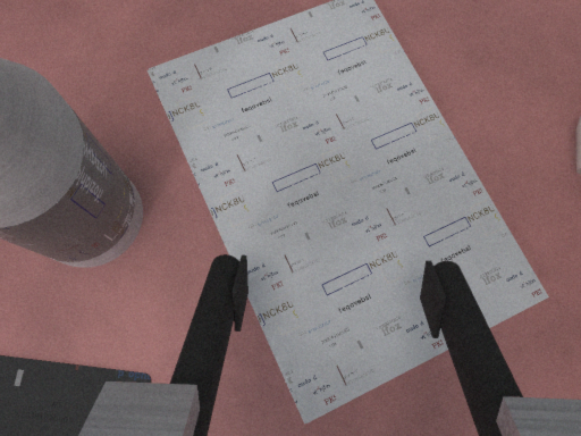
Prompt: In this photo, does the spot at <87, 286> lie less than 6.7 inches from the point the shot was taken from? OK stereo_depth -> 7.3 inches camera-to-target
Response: Nope

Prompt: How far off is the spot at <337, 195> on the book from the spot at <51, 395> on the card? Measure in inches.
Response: I get 5.1 inches.

